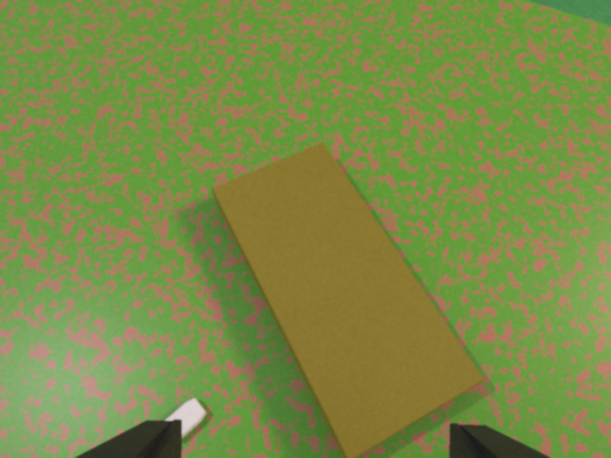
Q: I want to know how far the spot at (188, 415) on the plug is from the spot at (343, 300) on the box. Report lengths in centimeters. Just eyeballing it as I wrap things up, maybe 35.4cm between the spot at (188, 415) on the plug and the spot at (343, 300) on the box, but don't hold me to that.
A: 12.9cm
